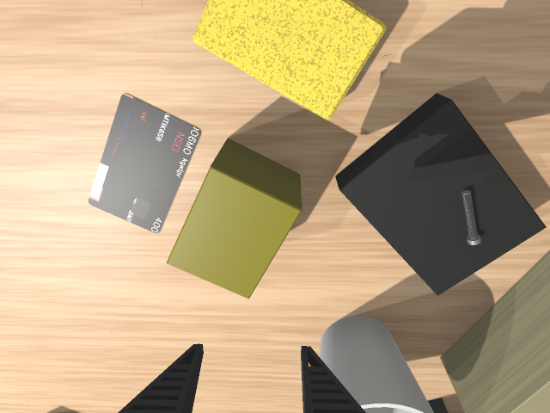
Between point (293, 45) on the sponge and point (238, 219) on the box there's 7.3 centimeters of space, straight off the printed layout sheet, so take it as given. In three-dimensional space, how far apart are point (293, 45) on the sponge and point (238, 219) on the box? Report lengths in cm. 7.3 cm
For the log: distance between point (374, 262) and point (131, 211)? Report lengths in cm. approximately 13.7 cm
